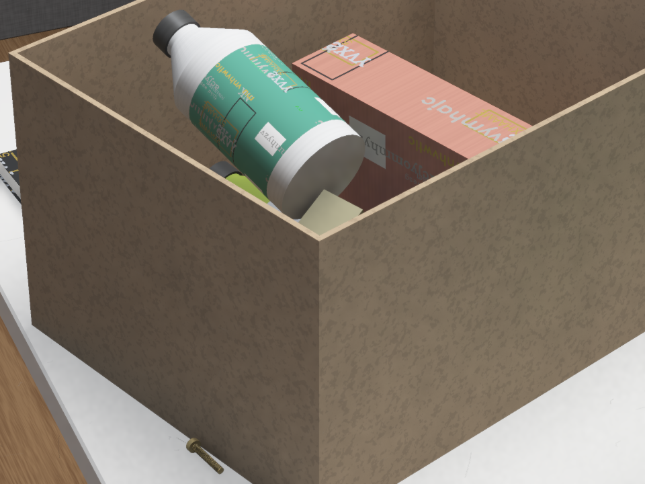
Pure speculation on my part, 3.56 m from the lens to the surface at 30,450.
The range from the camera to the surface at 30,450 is 2.9 m.
